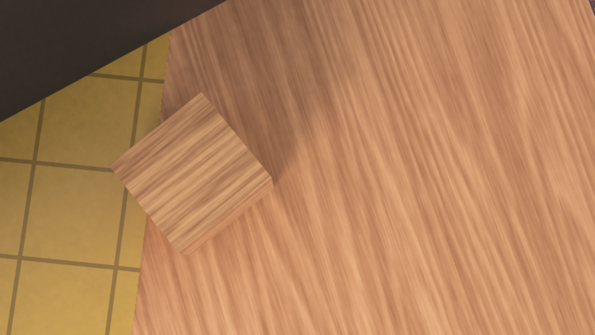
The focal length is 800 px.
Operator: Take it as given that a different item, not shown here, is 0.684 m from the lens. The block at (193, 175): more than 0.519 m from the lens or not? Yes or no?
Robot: no
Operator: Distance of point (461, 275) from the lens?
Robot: 0.367 m, roughly.
